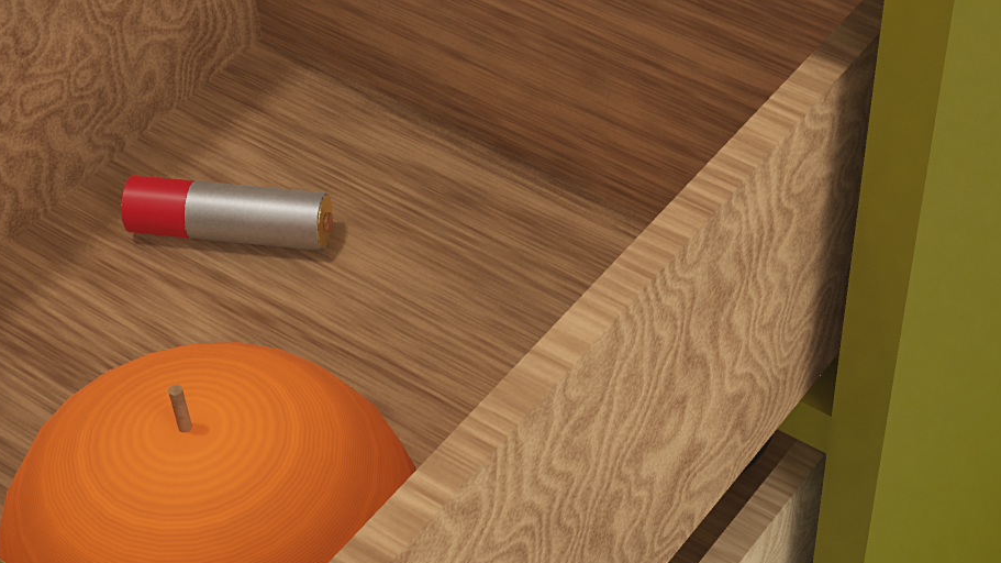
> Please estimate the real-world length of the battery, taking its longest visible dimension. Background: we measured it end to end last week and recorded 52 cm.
I think there's been a mix-up: it looks like 52 millimeters, not 52 cm.
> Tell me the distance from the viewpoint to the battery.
473 millimeters.
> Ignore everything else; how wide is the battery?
14 millimeters.
